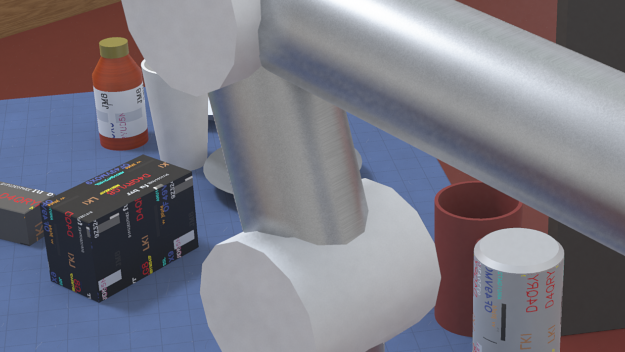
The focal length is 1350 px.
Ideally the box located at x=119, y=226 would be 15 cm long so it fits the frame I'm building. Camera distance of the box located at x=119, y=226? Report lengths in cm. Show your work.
Actual size ≈ 14.3 cm
Opposite edges: (48, 262), (193, 194)
Size in pixels = sqrt((193 - 48)^2 + (262 - 194)^2) = 160 px
Distance from the camera = focal length * actual size / size in pixels = 1350 * 14.3 / 160 = 120.7 cm
